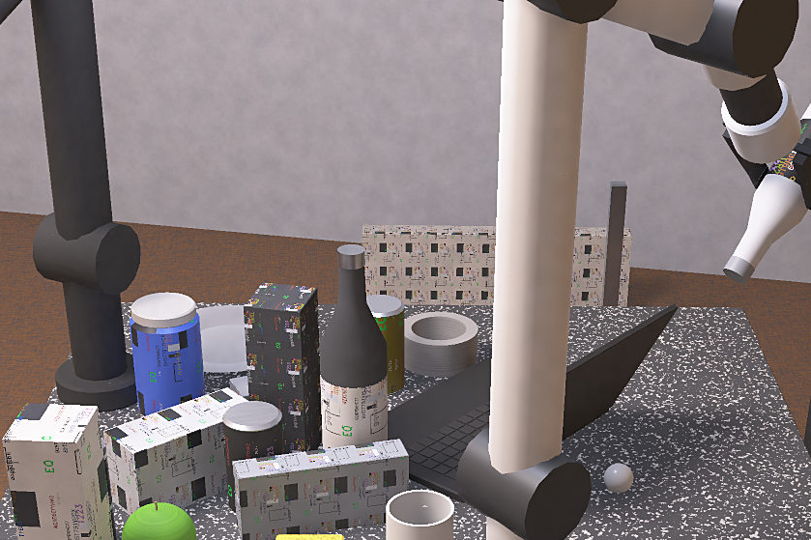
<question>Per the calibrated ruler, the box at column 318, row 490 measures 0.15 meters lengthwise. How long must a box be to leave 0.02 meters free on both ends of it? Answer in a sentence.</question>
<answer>It works out to 0.19 meters.</answer>
